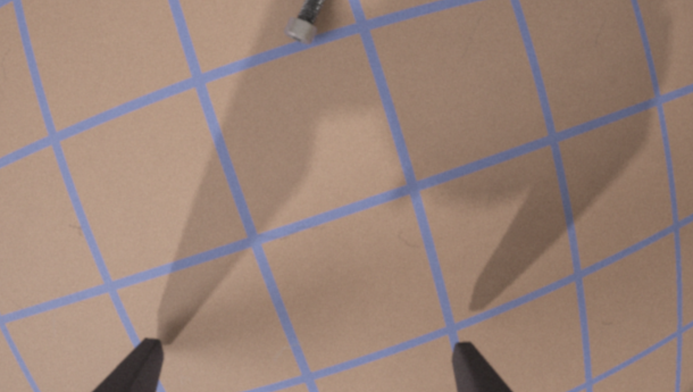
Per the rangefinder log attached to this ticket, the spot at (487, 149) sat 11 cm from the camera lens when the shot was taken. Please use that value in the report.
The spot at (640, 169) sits 12 cm from the camera.
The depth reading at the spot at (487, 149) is 11 cm.
